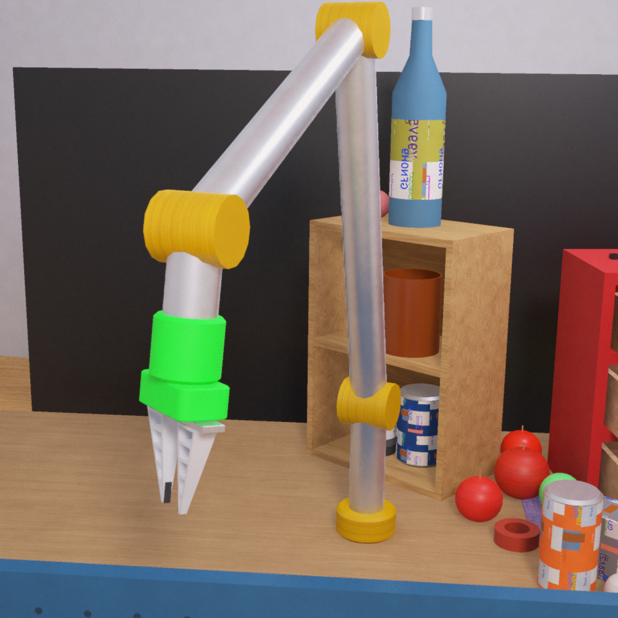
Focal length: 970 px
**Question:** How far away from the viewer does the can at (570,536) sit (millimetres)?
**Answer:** The distance from the camera to the can at (570,536) is 1077mm.

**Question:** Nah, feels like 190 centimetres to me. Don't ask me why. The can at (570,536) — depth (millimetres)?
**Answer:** Seen from the camera, the can at (570,536) lies at a depth of 1077mm.

